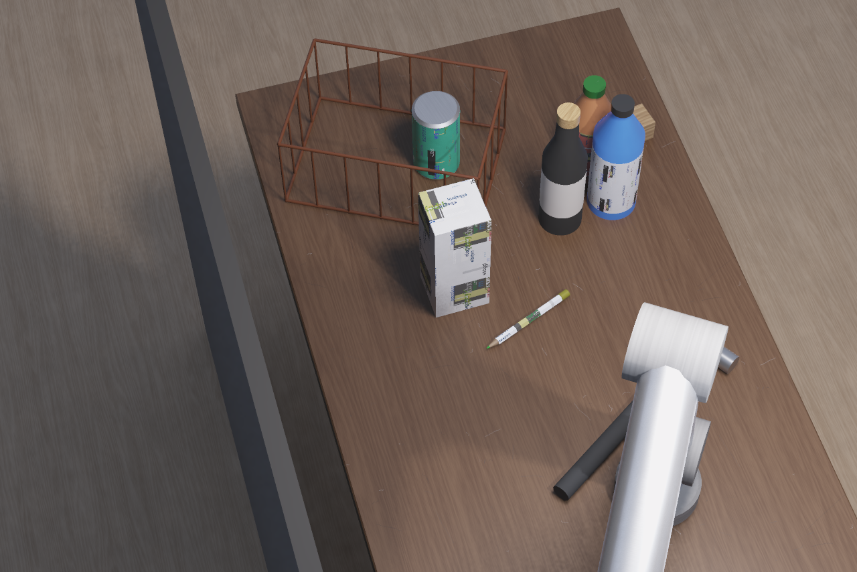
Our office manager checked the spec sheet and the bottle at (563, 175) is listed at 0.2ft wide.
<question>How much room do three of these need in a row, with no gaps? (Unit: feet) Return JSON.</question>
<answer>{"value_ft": 0.6}</answer>
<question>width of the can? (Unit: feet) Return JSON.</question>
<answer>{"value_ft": 0.2}</answer>
